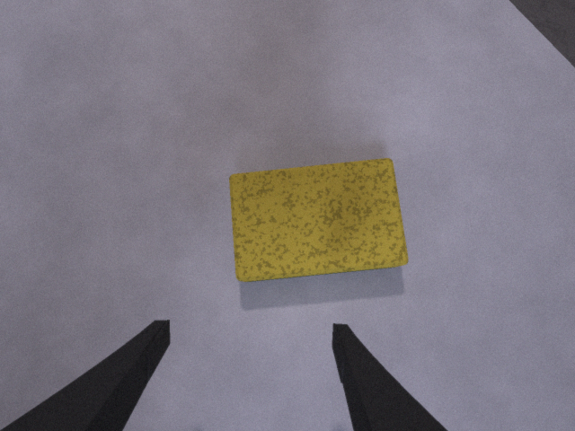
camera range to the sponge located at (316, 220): 8 inches
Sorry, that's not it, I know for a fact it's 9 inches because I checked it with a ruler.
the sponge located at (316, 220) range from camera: 9 inches
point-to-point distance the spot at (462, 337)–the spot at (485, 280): 1.6 inches
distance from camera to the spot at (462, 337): 9.4 inches
